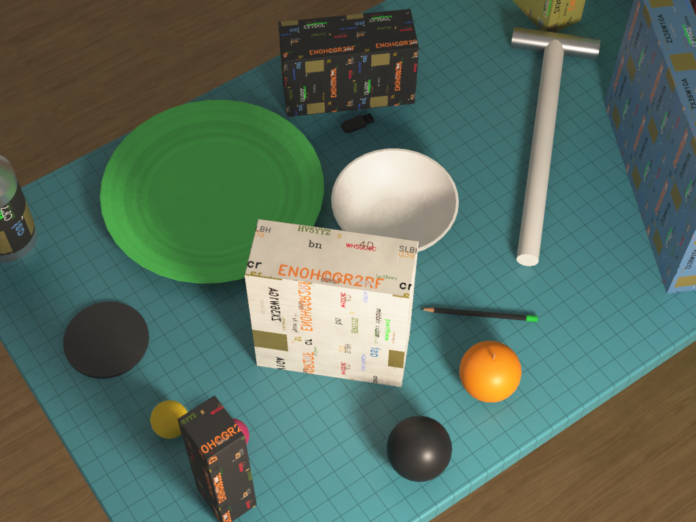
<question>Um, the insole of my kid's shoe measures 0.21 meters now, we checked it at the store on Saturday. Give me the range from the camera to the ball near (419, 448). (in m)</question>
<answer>1.21 meters</answer>
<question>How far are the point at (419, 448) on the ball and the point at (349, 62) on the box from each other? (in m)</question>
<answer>0.48 meters</answer>
